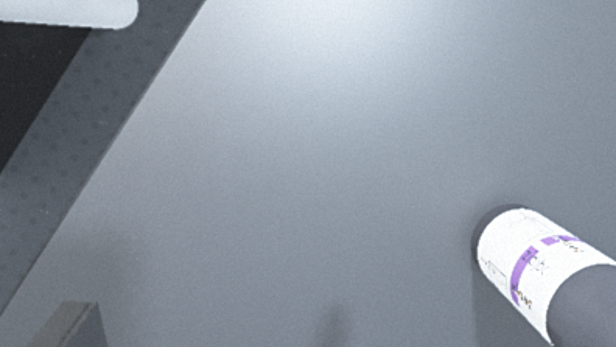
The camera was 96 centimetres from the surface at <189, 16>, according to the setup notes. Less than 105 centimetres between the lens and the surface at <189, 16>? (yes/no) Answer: Yes.
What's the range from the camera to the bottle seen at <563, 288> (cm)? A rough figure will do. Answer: 23 centimetres.
